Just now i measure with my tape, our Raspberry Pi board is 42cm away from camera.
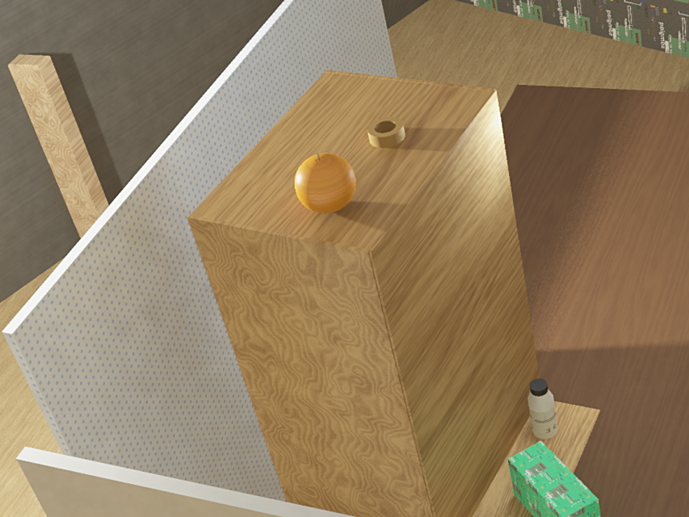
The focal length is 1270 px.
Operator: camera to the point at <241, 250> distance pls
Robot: About 177cm.
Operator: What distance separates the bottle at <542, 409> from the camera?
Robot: Estimated at 215cm.
